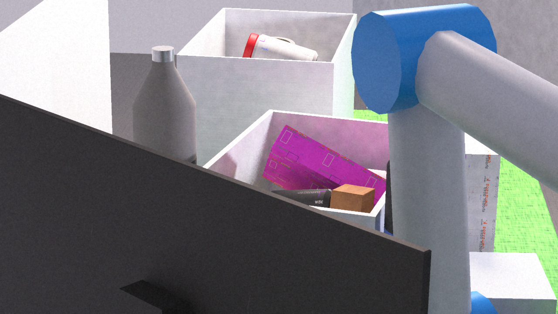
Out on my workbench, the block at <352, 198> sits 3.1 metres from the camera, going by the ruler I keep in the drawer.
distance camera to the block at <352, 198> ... 3.1 metres
